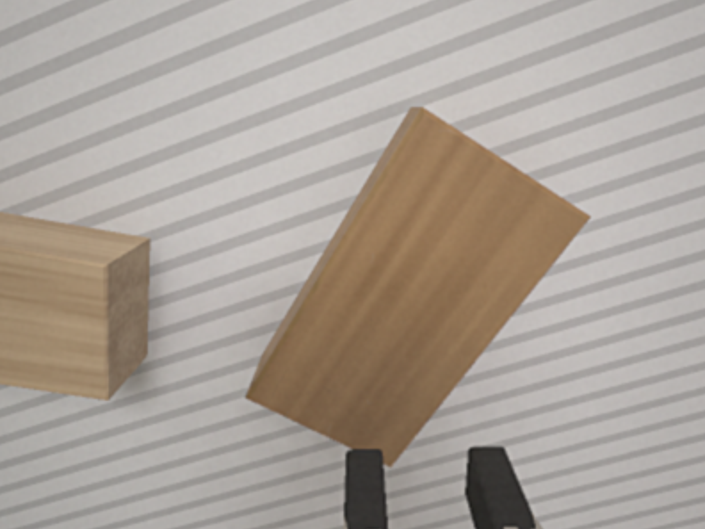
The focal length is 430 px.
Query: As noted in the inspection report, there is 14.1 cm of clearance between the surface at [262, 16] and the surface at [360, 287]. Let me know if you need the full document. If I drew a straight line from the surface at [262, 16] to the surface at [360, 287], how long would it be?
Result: 14.1 cm
